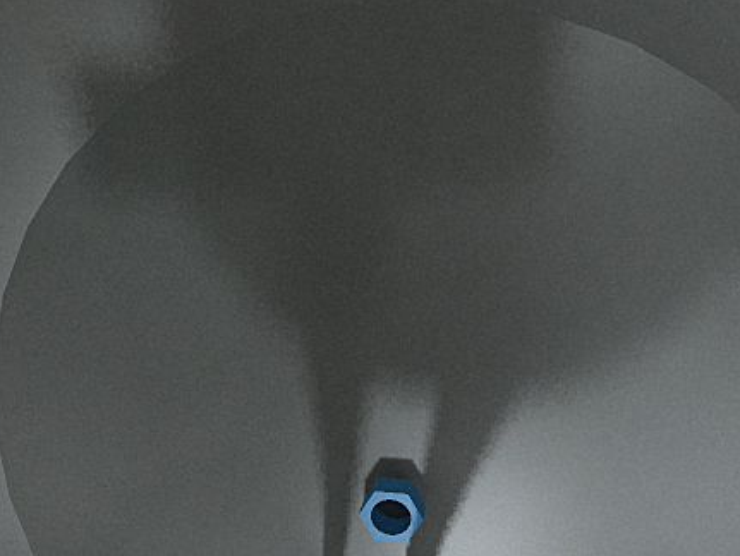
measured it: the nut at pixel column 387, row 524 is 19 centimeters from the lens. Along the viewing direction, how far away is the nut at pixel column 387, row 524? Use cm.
19
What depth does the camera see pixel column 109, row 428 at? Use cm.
20
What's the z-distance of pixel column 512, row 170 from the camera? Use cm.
17
